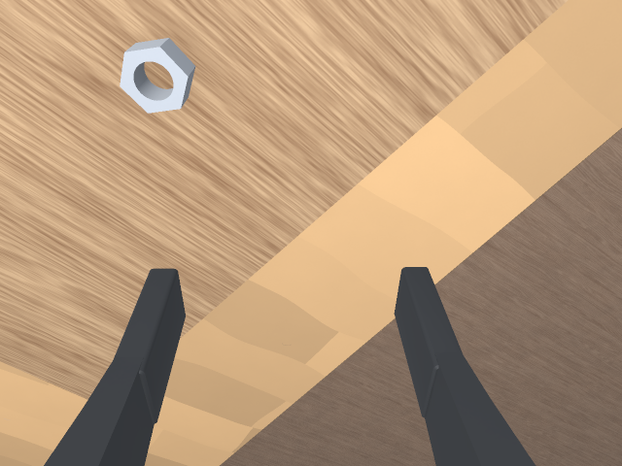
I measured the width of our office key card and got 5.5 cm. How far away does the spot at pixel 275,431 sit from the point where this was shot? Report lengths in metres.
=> 2.031 m
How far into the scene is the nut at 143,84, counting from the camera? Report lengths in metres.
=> 0.197 m
